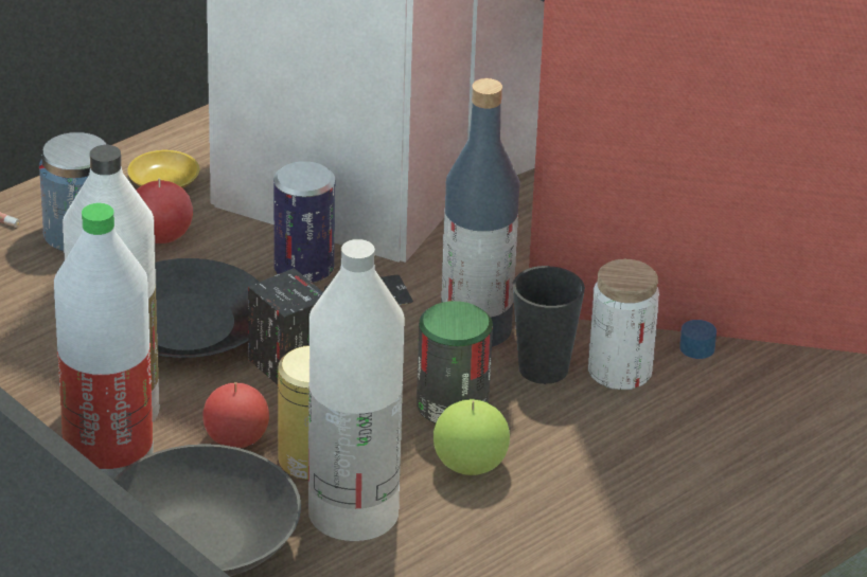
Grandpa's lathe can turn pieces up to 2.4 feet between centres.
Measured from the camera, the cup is 9.3 feet away.
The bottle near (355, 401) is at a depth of 8.5 feet.
